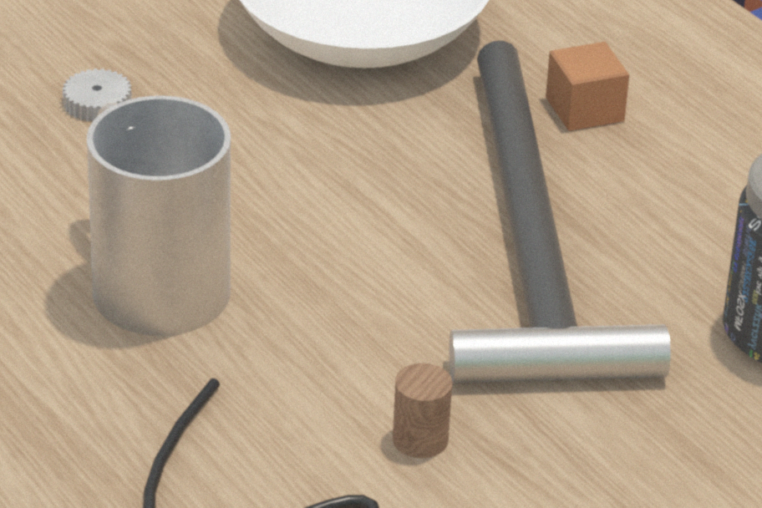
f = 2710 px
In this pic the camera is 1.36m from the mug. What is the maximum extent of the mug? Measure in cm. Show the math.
Depth = 136.0 cm (from the question)
Edge pixels: (158, 96), (158, 335)
Apparent size = 335 − 96 = 239 px
True size = depth × apparent size ÷ focal length = 136.0 × 239 ÷ 2710 = 12.0 cm
